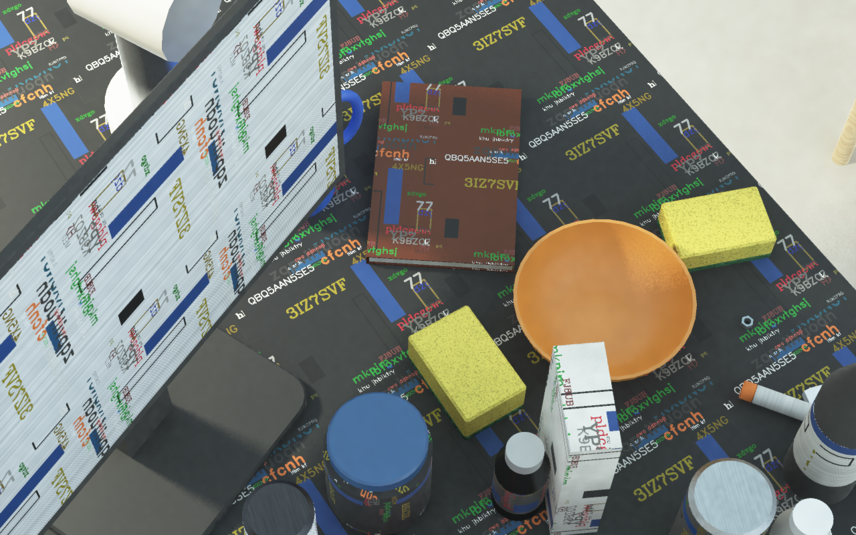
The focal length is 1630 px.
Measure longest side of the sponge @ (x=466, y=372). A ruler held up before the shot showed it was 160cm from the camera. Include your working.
Distance from the camera = 160.0 cm (your figure)
Edge pixels: (433, 323), (499, 420)
Apparent size = √((499 - 433)² + (420 - 323)²) = 117 px
Real size = distance from the camera × apparent size / focal length = 160.0 × 117 / 1630 = 11.5 cm
